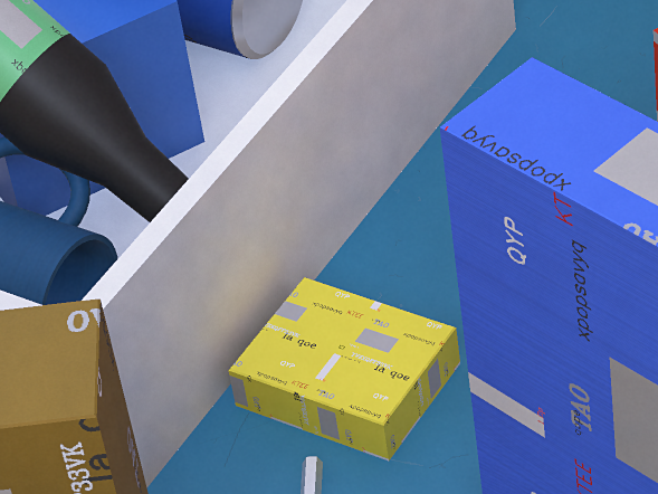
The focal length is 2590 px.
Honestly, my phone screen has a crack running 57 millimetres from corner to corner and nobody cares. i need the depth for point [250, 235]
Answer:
1263 millimetres.
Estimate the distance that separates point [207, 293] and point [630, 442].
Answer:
280 millimetres.
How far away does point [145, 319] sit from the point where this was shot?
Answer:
1198 millimetres.
